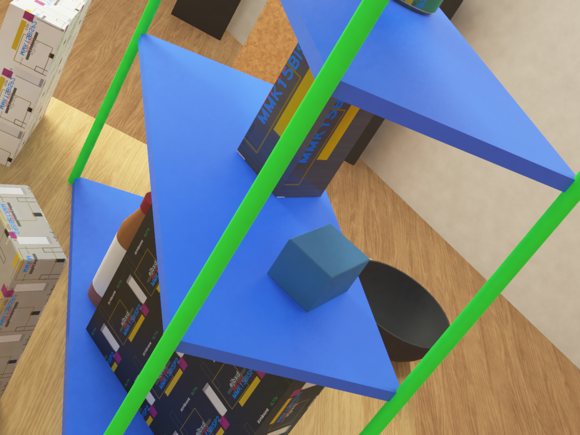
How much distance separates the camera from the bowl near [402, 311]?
approximately 43.8 in
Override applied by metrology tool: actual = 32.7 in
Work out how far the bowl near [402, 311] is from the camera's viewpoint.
32.7 in
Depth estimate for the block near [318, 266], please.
approximately 18.4 in
